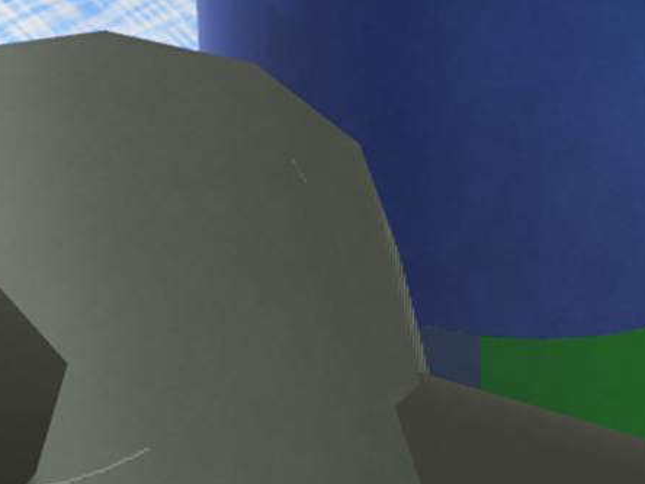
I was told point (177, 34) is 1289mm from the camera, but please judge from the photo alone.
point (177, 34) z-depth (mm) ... 1153
